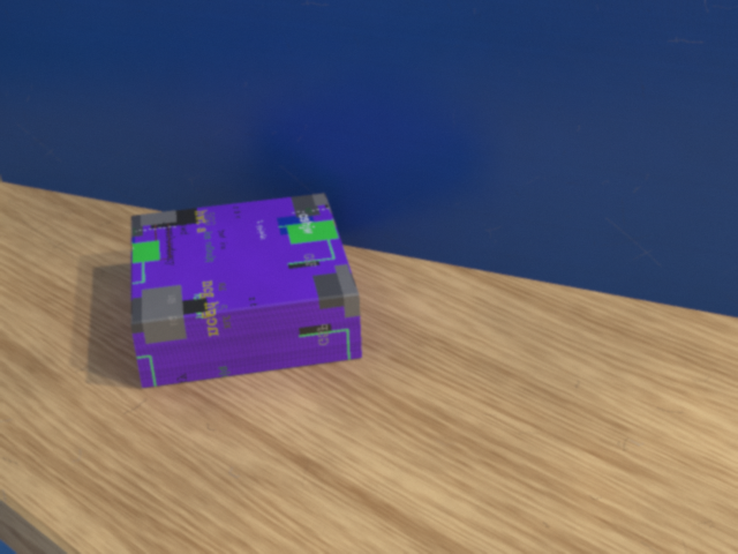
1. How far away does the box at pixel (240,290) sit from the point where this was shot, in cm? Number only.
42.5
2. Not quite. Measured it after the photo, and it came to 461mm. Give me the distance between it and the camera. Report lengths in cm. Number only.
46.1
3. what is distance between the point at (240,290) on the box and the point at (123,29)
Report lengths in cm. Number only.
17.3
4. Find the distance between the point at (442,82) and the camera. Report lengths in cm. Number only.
49.1
